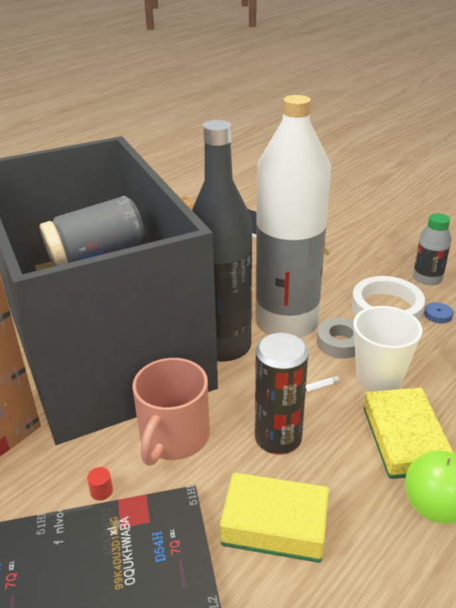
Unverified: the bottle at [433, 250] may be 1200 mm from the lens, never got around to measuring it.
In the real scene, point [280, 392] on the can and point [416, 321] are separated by 214 mm, point to point.
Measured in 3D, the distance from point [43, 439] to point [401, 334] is 439 mm.
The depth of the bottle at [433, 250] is 908 mm.
